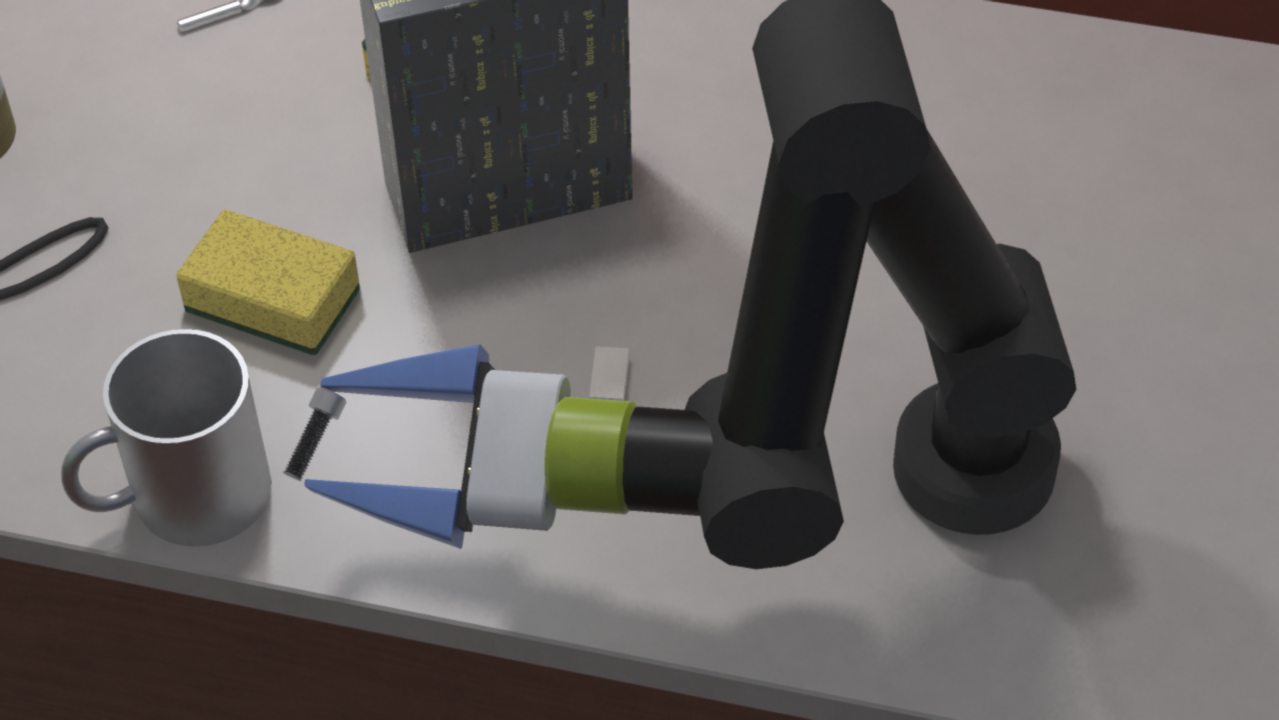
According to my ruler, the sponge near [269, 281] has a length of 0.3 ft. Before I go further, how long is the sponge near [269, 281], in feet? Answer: It's 0.3 ft.
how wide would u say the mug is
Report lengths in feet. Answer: 0.3 ft wide.
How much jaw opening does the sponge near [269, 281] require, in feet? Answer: 0.2 ft wide.
